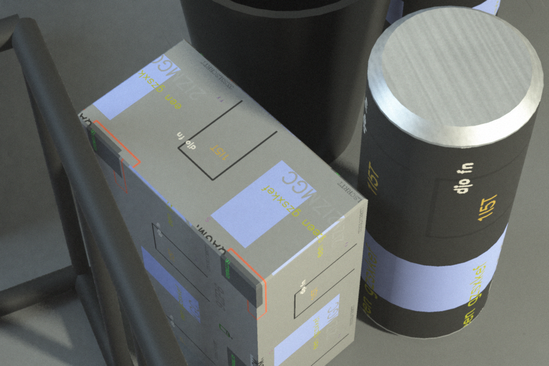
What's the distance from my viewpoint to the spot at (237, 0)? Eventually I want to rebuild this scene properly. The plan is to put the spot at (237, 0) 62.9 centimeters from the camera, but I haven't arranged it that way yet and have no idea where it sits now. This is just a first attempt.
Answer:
~54.5 centimeters
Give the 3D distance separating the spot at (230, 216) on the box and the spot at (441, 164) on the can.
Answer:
~6.7 centimeters
